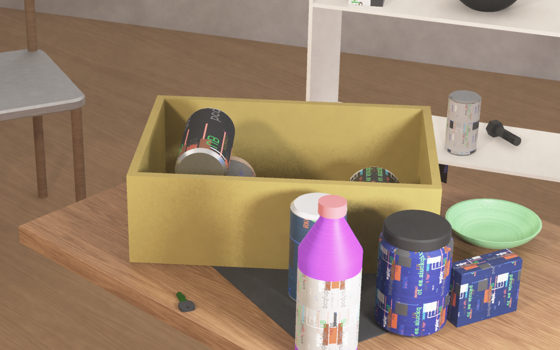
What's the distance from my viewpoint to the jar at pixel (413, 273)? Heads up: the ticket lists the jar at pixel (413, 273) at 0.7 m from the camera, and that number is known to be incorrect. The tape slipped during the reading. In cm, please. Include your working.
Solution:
Physical size ≈ 8.1 cm
Endpoints: (377, 270), (450, 276)
Apparent size = √((450 - 377)² + (276 - 270)²) = 73 px
Focal length ≈ 1230 px
Distance from the camera = focal length × physical size / apparent size = 1230 × 8.1 / 73 = 136.5 cm
